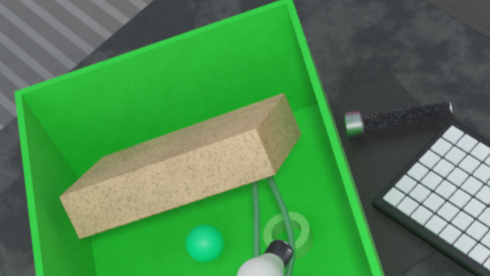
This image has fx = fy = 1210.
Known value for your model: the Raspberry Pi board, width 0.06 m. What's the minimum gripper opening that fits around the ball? Roughly 0.04 m
